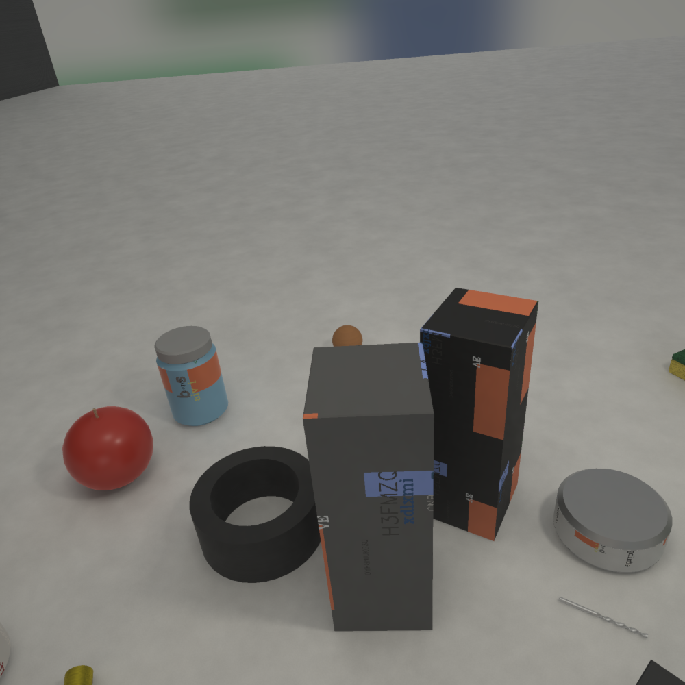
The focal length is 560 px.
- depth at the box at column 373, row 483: 33.1cm.
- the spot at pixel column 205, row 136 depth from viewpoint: 214.3cm.
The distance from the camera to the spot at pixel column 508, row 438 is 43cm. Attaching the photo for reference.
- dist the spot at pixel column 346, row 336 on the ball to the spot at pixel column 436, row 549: 31.3cm.
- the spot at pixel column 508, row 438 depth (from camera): 43cm.
